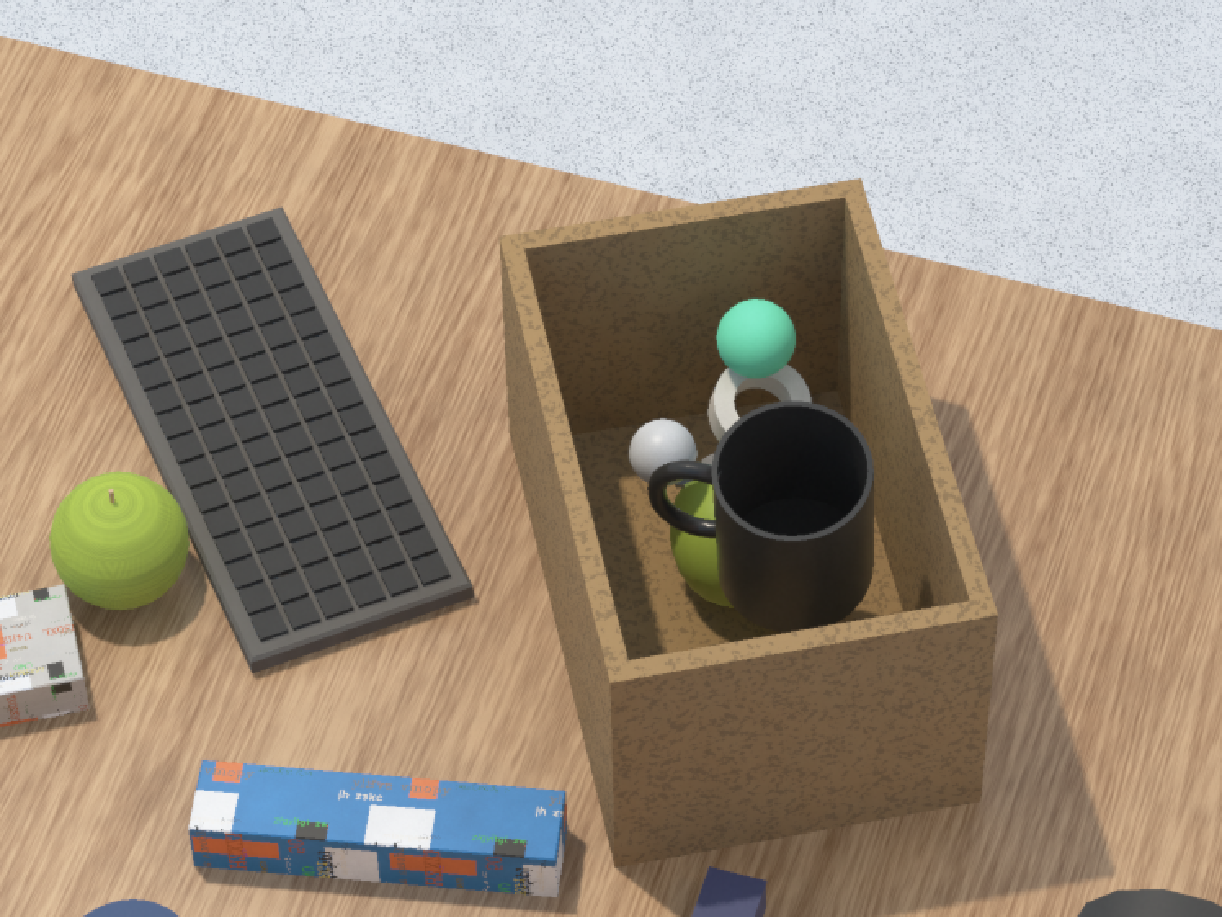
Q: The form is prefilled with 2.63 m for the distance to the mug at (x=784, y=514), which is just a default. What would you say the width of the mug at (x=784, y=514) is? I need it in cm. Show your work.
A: Depth ≈ 239.1 cm
Edge pixels: (717, 563), (873, 468)
Size in the image = √((873 - 717)² + (563 - 468)²) = 183 px
Focal length ≈ 4580 px
Physical size = depth · size in the image / focal length = 239.1 · 183 / 4580 = 9.6 cm
